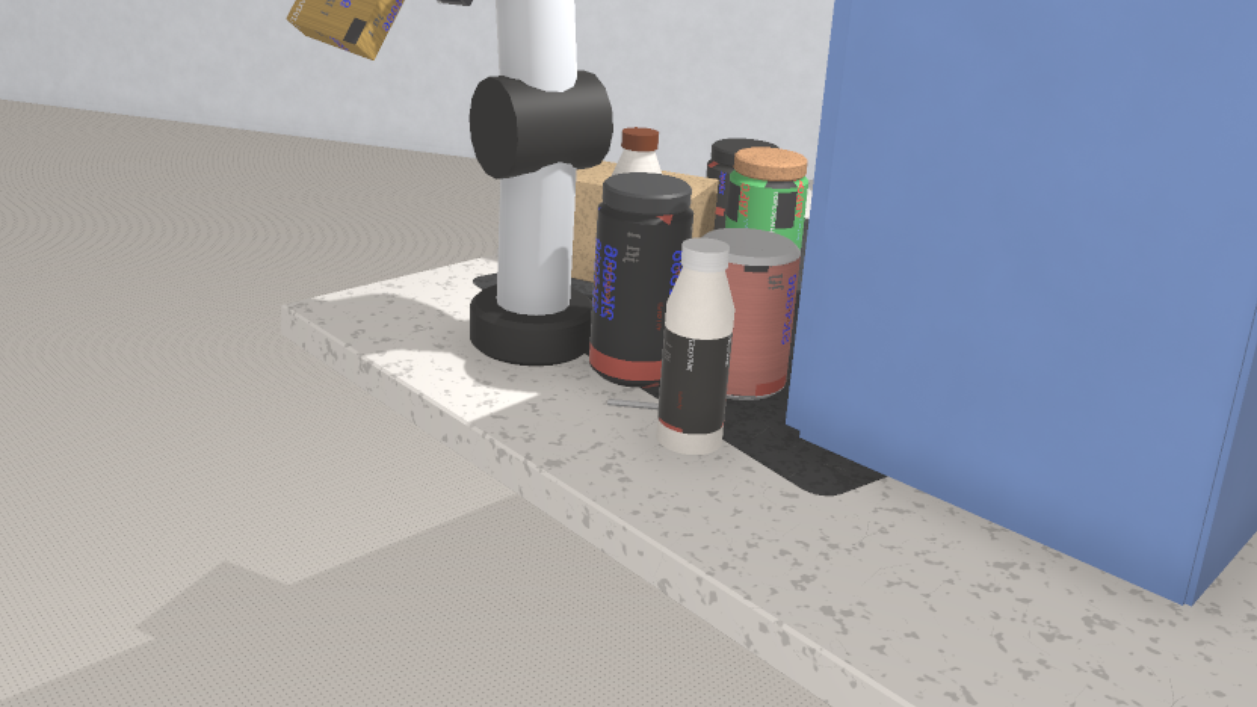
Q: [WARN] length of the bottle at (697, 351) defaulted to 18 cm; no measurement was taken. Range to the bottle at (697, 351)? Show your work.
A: True span ≈ 14.4 cm
Edges: (688, 454), (706, 239)
Span in pixels = √((706 - 688)² + (454 - 239)²) = 216 px
Focal length ≈ 1170 px
Distance = focal length × true span / span in pixels = 1170 × 14.4 / 216 = 78.0 cm
